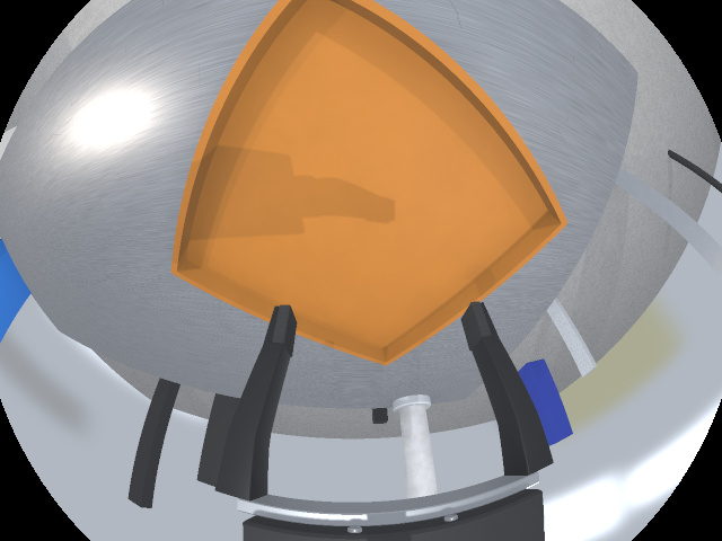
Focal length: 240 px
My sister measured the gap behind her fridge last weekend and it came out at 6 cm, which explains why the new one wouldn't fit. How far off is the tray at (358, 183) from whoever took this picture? Maybe 17 cm.
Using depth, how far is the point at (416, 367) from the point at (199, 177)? Straight line: 40 cm.
